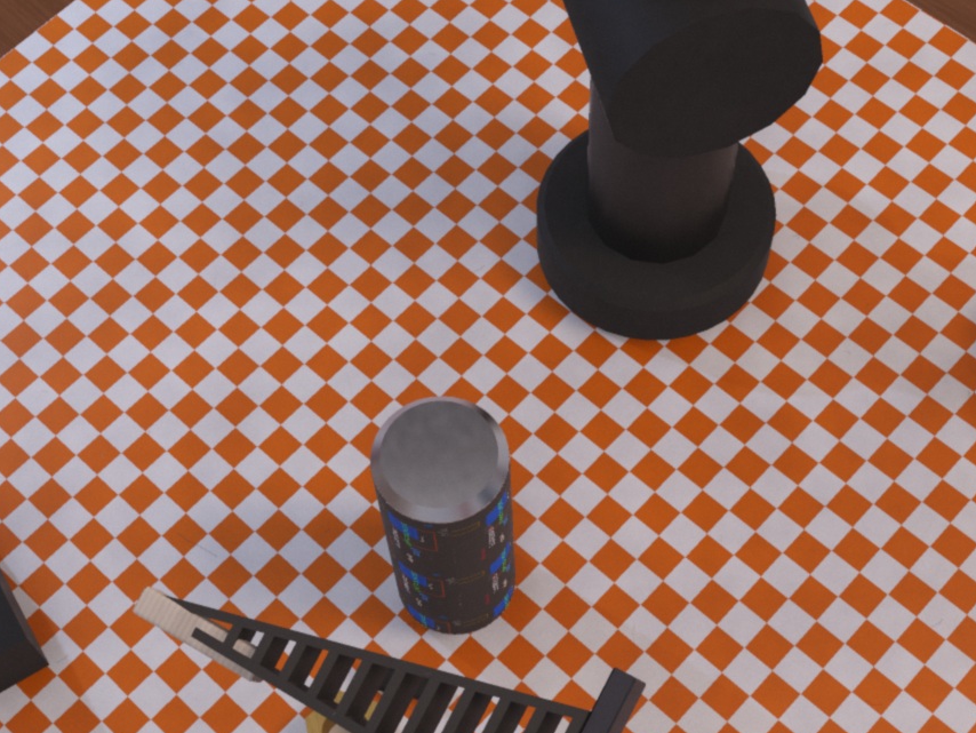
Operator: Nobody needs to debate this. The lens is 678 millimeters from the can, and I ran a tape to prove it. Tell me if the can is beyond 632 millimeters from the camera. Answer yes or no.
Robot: yes
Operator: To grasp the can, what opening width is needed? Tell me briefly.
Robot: 55 millimeters wide.
